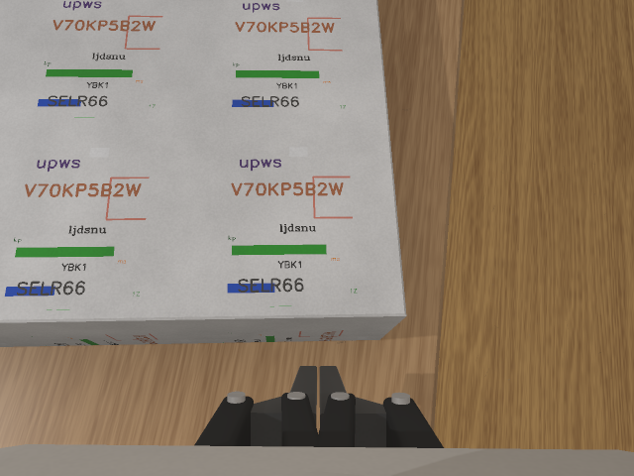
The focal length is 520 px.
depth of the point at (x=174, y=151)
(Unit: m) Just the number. 0.195
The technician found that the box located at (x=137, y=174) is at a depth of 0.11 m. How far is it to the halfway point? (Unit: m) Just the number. 0.055
